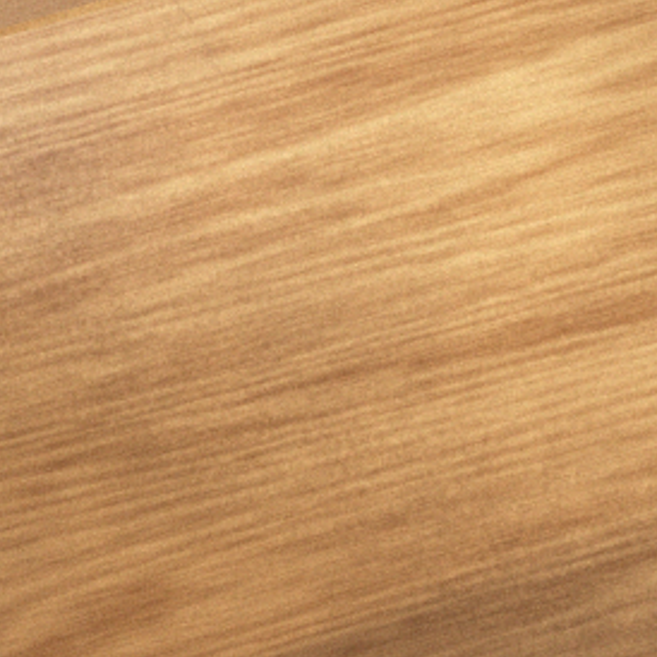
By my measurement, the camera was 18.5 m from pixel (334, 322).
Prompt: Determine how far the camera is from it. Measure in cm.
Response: Roughly 18.5 cm. The 18.5 m figure must have the wrong number or unit.

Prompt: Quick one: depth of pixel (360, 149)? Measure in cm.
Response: 18.3 cm

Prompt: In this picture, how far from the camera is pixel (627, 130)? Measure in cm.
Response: 18.5 cm

